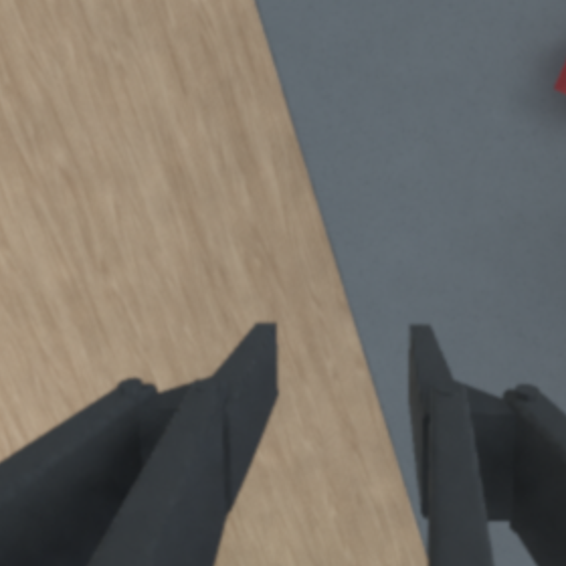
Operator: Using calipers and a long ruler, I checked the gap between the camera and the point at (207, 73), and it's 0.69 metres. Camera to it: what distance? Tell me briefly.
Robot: The camera is 0.69 metres from the point at (207, 73).
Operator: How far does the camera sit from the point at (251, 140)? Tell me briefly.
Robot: 0.709 metres from the camera.
